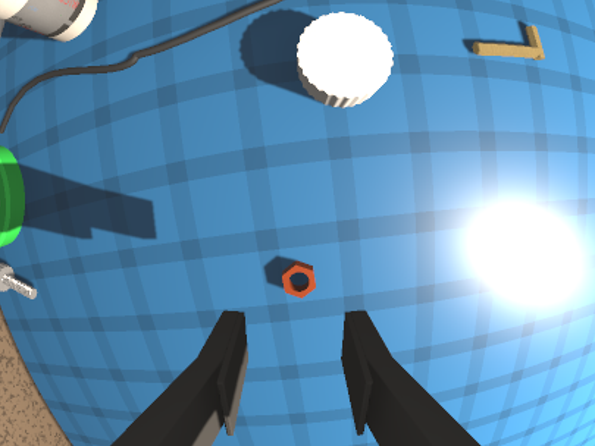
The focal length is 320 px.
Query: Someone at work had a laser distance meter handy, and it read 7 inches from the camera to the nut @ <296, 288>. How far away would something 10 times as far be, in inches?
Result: 70
